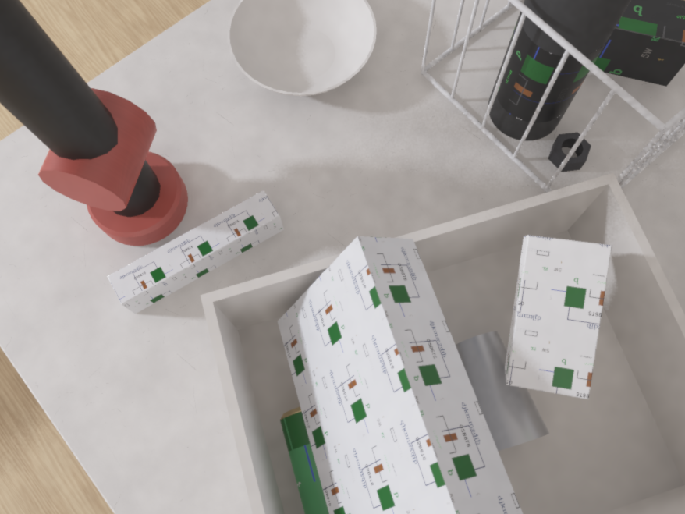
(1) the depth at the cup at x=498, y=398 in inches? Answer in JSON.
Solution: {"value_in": 21.8}
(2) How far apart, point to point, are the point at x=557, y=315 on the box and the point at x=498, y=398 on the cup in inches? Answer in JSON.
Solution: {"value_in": 4.4}
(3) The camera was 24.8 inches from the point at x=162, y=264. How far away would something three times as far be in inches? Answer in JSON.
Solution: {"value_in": 74.4}
